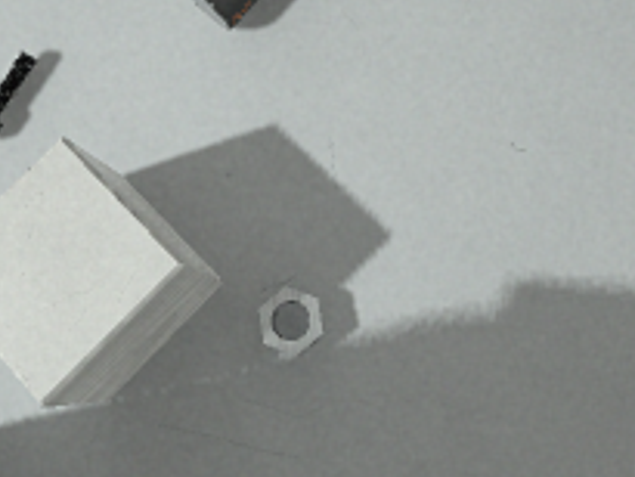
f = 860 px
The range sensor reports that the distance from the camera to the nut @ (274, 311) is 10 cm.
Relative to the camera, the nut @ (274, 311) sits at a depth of 10 cm.
